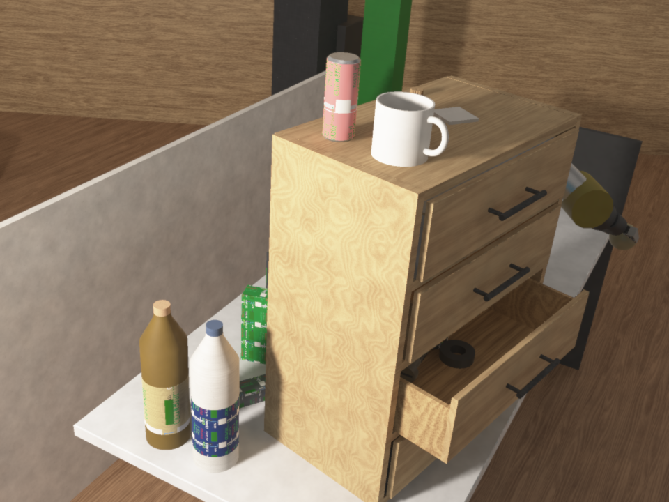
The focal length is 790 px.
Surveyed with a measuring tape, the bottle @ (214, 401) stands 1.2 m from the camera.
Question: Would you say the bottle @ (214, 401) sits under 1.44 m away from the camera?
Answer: Yes

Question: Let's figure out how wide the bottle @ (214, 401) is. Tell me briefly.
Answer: 0.07 m wide.

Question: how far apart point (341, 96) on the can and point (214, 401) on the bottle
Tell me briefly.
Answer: 0.5 m

